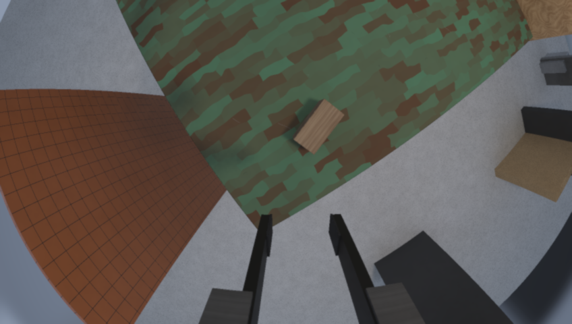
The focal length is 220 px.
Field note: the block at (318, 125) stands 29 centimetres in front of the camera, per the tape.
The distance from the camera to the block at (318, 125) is 29 centimetres.
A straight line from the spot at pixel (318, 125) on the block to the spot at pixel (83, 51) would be 208 centimetres long.
